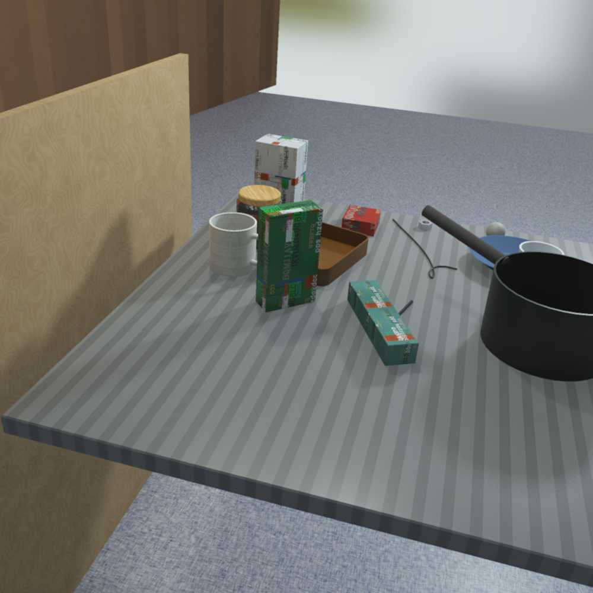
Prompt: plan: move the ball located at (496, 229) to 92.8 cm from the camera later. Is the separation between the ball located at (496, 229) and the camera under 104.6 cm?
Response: no

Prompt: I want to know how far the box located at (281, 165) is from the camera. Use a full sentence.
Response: The box located at (281, 165) sits 129.4 cm from the camera.

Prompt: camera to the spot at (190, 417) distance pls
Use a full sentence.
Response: The distance between the lens and the spot at (190, 417) is 80.4 cm.

